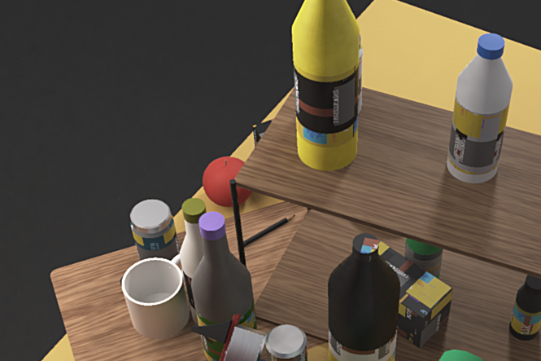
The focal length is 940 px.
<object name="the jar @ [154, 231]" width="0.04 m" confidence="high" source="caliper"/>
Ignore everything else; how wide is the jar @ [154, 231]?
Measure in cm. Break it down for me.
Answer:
True size = 4.0 cm (from the question)
So the width is 4.0 cm.
